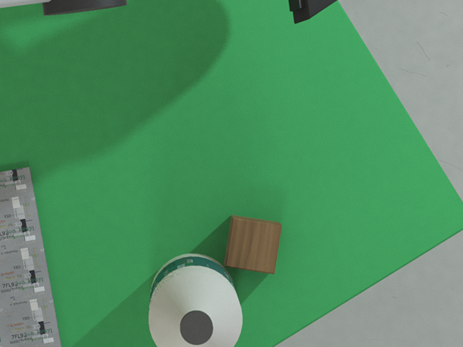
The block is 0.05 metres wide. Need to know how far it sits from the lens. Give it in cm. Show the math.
Real size = 5.0 cm (from the question)
Edge pixels: (227, 240), (278, 248)
Apparent size = √((278 − 227)² + (248 − 240)²) = 52 px
Focal length ≈ 2310 px
Distance = focal length × real size / apparent size = 2310 × 5.0 / 52 = 222.1 cm
